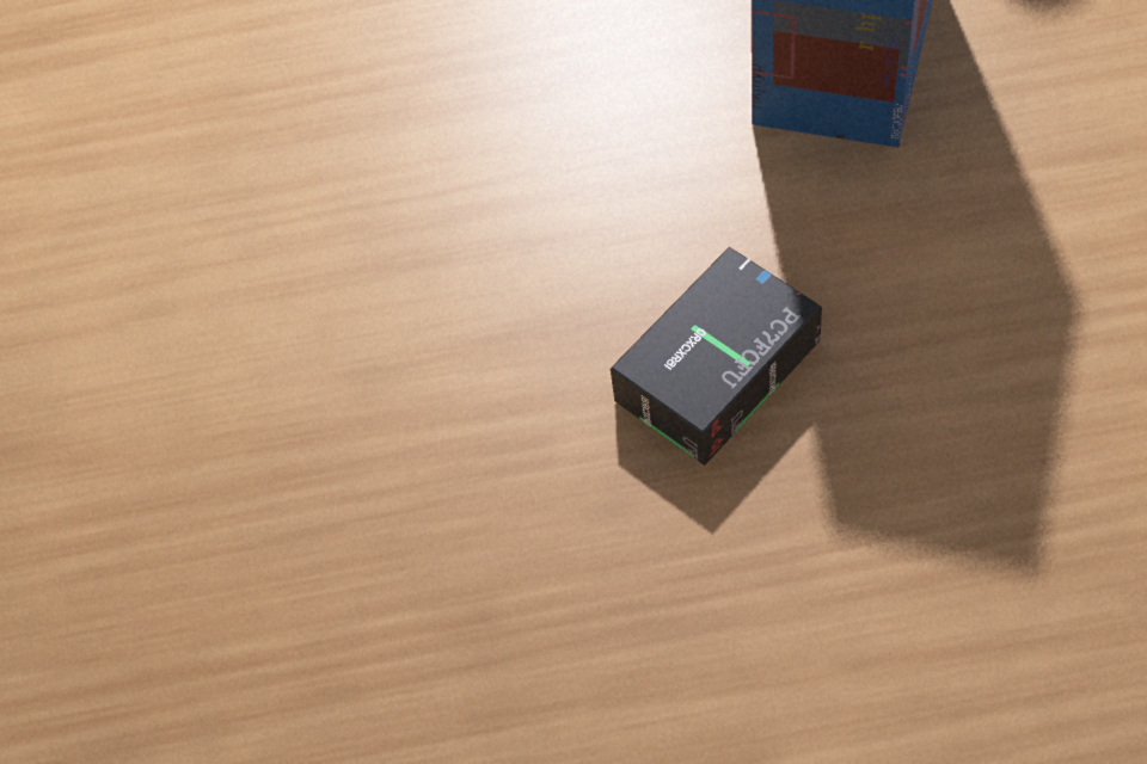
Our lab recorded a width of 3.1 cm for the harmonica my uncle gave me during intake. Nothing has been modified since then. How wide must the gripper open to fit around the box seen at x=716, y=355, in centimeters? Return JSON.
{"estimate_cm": 5.1}
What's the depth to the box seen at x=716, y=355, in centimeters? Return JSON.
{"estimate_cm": 68.7}
